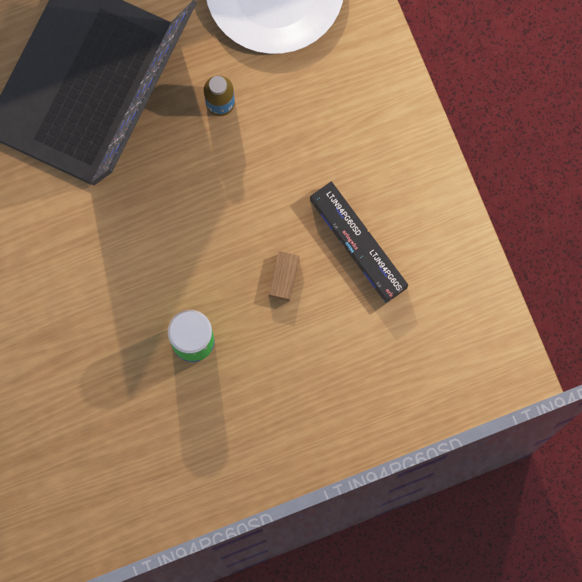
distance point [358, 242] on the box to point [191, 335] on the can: 0.34 m
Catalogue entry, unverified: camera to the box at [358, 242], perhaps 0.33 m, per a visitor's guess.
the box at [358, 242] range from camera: 3.49 m
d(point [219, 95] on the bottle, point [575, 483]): 1.23 m
